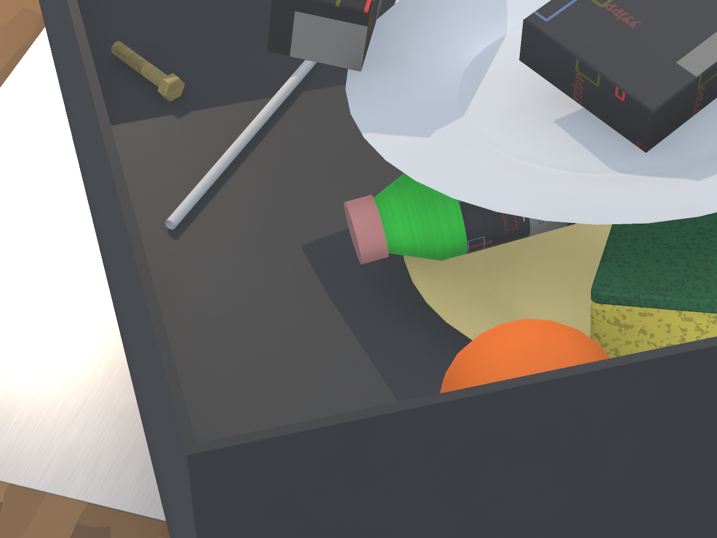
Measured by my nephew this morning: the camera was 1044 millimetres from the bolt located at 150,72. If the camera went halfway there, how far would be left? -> 522 millimetres.
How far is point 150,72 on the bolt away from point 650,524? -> 437 millimetres.
